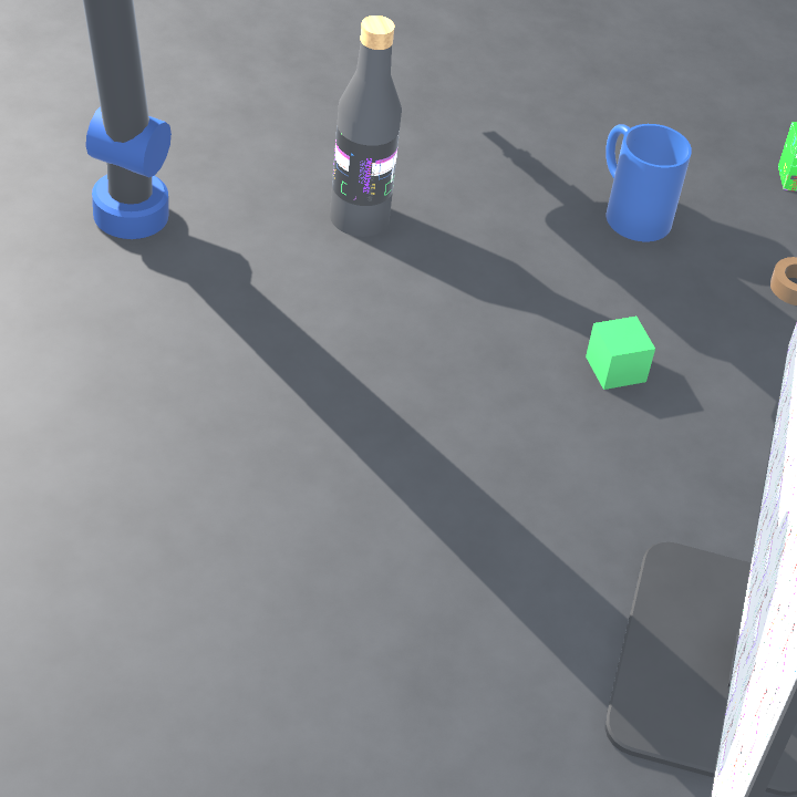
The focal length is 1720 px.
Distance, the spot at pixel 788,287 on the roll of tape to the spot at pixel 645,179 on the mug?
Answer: 0.18 m
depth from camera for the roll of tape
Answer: 1.74 m
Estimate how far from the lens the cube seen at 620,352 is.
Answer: 1.6 m
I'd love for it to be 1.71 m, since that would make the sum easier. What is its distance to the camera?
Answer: 1.6 m
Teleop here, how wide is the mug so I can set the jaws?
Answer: 0.07 m
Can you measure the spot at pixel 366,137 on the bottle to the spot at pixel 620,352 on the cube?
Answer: 0.32 m
